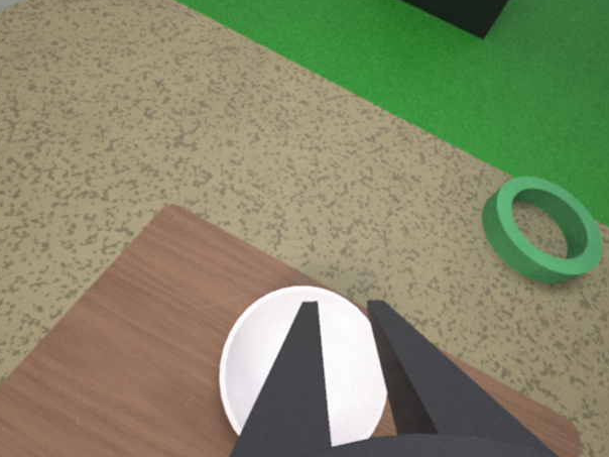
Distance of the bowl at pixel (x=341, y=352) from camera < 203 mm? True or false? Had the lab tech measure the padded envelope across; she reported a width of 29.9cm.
False

